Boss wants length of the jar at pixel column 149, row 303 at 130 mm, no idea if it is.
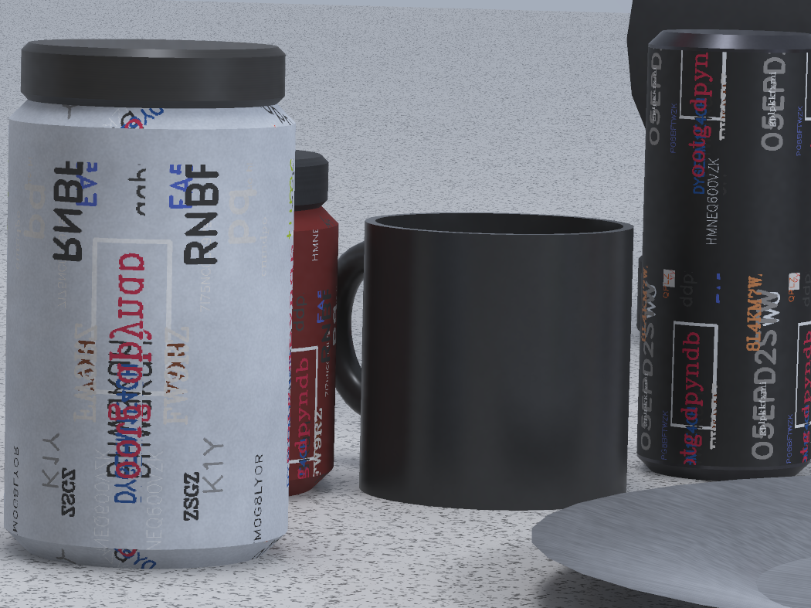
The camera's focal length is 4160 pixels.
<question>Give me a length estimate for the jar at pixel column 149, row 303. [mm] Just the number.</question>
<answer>136</answer>
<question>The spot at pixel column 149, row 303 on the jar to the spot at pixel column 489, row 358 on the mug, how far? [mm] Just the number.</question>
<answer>153</answer>
